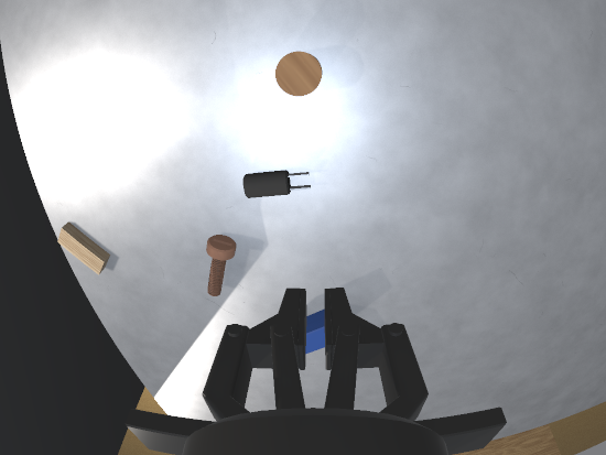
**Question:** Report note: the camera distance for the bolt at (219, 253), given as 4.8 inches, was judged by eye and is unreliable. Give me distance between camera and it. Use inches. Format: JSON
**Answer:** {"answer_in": 12.6}

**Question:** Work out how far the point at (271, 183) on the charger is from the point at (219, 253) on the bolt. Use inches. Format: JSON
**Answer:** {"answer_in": 3.5}

